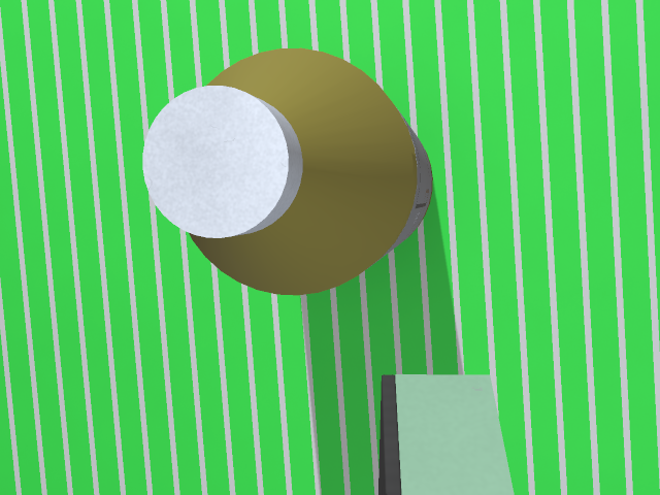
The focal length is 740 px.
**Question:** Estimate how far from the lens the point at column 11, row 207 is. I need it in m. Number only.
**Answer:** 0.389

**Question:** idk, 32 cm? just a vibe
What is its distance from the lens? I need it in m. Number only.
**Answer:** 0.389

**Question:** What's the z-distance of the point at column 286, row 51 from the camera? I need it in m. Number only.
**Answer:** 0.205

